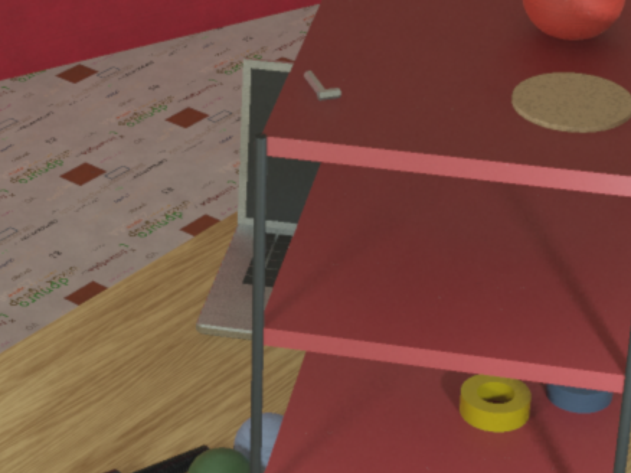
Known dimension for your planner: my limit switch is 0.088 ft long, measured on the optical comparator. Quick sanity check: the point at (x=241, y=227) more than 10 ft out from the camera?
no
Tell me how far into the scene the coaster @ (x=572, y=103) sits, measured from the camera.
about 5 ft
